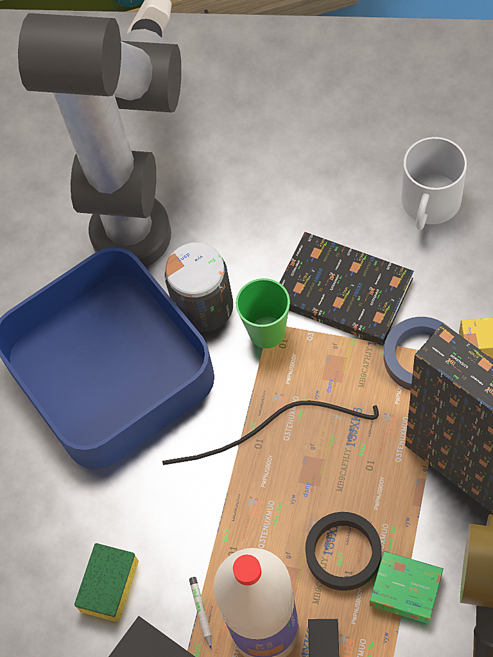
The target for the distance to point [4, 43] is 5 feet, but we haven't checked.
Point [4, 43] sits 7 feet from the camera.
